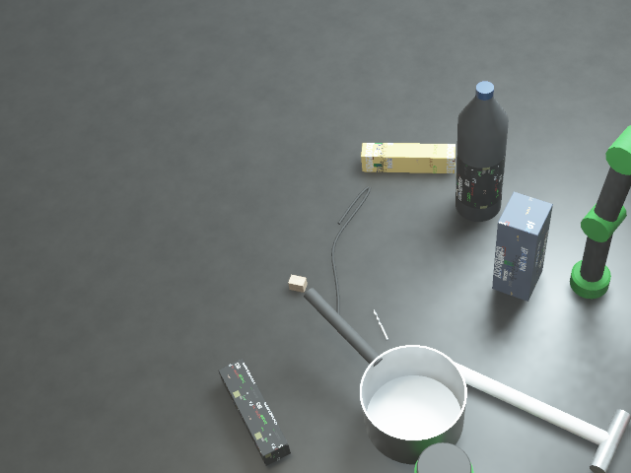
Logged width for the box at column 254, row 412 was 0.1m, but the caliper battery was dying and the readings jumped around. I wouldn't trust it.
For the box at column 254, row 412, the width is 0.05m.
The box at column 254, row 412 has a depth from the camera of 1.57m.
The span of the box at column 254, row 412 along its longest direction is 0.19m.
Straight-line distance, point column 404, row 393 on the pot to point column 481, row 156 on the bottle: 0.44m.
